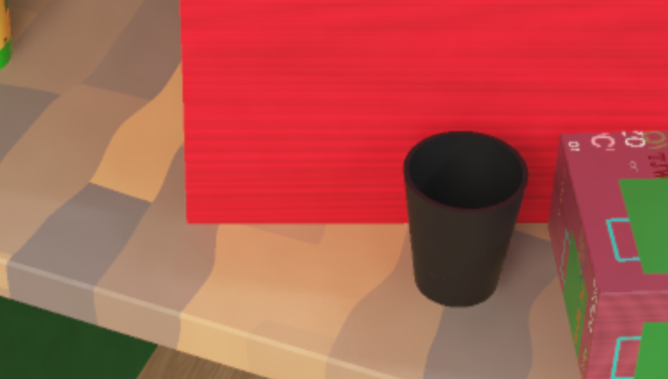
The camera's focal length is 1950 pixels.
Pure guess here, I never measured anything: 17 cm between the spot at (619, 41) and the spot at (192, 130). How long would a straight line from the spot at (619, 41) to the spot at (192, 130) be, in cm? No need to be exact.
24

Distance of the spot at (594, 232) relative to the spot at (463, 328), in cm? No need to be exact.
10

